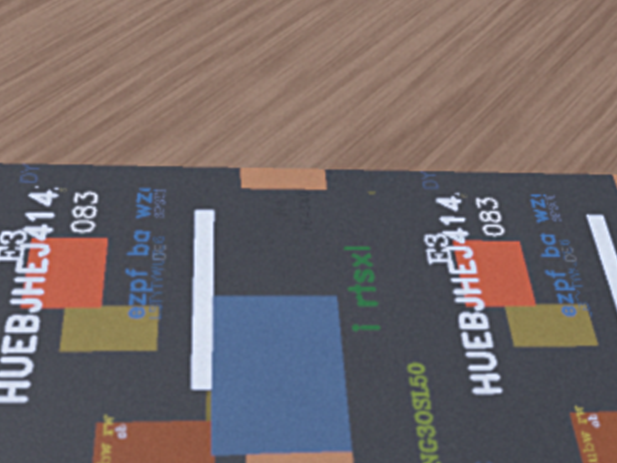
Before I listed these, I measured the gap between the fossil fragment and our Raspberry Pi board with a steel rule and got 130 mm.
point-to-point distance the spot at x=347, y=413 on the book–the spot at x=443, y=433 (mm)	15
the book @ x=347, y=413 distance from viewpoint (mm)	134
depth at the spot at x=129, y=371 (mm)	136
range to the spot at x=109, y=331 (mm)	140
